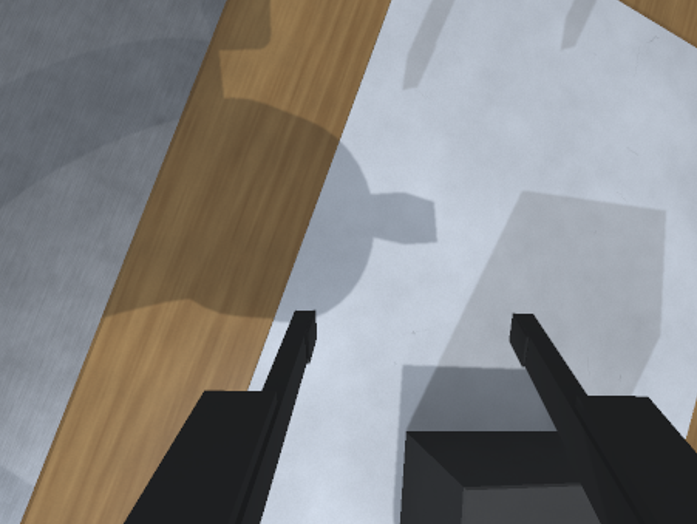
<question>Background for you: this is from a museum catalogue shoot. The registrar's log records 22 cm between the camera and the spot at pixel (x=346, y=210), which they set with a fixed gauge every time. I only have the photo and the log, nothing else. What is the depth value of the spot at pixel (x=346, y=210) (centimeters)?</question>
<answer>22</answer>
